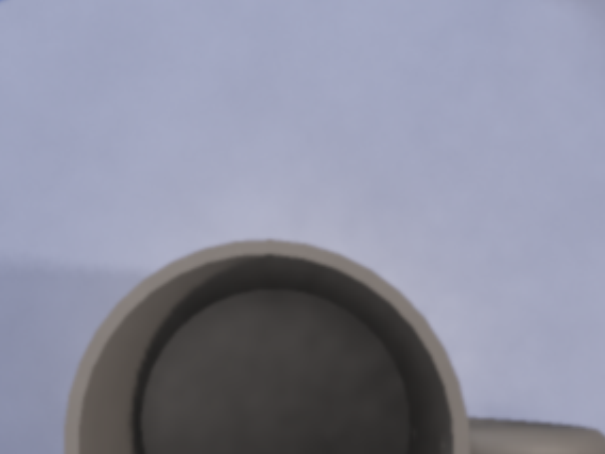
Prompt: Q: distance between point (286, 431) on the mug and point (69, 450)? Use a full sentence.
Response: The 3D distance between point (286, 431) on the mug and point (69, 450) comes to 110 mm.

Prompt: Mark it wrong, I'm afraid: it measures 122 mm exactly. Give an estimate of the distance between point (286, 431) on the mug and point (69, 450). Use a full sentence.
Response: As the crow flies, point (286, 431) on the mug to point (69, 450) is 122 mm.

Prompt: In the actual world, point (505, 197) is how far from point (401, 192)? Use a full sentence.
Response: Measured point to point, point (505, 197) and point (401, 192) are 32 mm apart.

